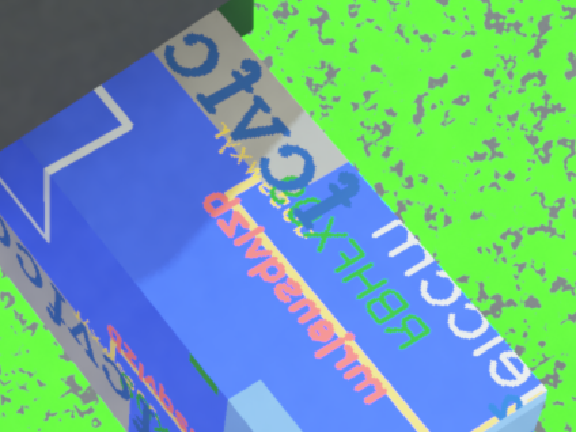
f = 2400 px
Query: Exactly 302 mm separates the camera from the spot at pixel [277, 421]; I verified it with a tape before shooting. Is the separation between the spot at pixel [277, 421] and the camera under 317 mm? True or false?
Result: true
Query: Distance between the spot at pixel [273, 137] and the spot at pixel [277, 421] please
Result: 43 mm
